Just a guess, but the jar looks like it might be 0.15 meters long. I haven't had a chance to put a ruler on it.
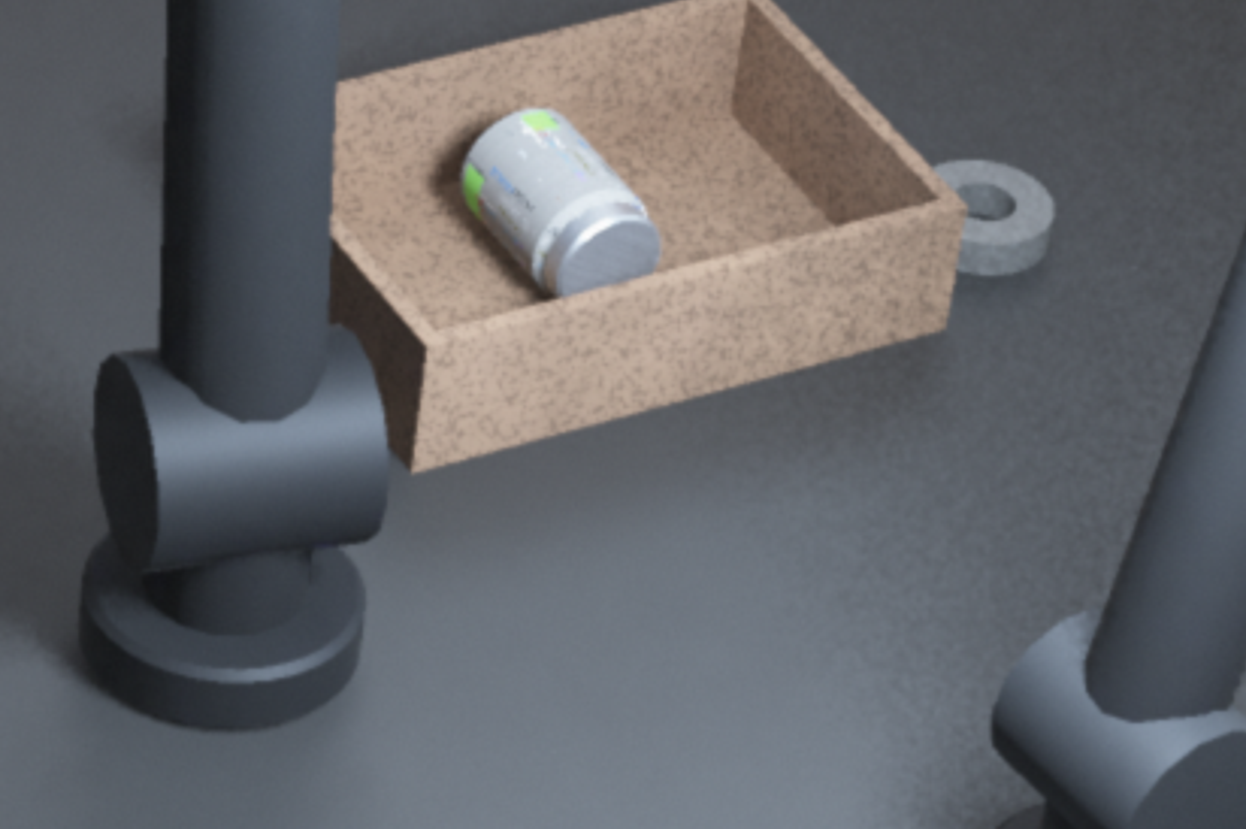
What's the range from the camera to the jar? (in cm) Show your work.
Real size ≈ 10.1 cm
Endpoints: (488, 130), (621, 279)
Apparent size = sqrt((621 - 488)^2 + (279 - 130)^2) = 200 px
Focal length ≈ 7250 px
Distance from the camera = focal length * real size / apparent size = 7250 * 10.1 / 200 = 366.1 cm
